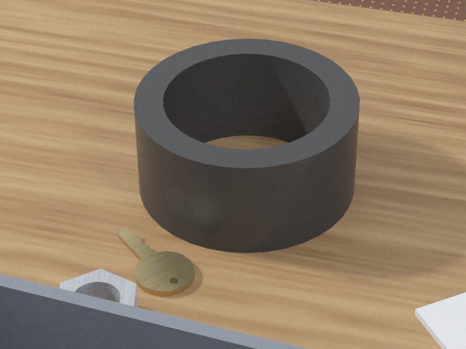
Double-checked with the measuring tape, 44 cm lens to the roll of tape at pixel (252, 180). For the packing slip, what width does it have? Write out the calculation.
Distance from the camera = 44.0 cm (as stated)
Endpoints: (136, 145), (356, 145)
Apparent span = 356 − 136 = 220 px
Focal length ≈ 1340 px
Physical span = distance from the camera × apparent span / focal length = 44.0 × 220 / 1340 = 7.2 cm
